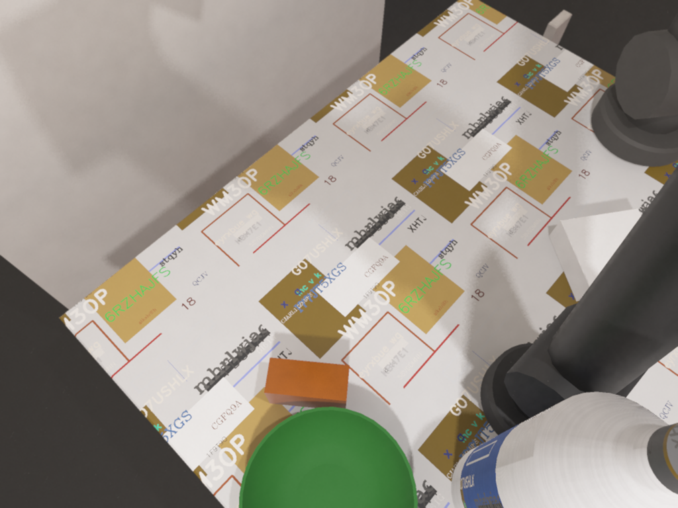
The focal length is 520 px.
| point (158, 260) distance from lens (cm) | 60 |
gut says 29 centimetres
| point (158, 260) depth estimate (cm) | 60 |
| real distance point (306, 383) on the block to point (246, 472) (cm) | 9 |
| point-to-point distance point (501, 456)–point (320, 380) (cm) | 19 |
